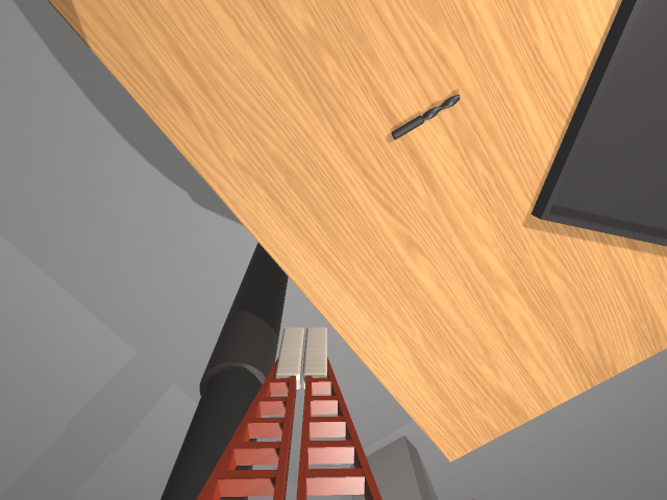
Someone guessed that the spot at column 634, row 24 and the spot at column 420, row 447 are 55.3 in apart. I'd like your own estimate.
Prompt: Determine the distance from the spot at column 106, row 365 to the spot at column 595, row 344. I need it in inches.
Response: 54.6 in.

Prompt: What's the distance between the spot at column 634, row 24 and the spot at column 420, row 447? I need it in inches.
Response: 59.3 in.

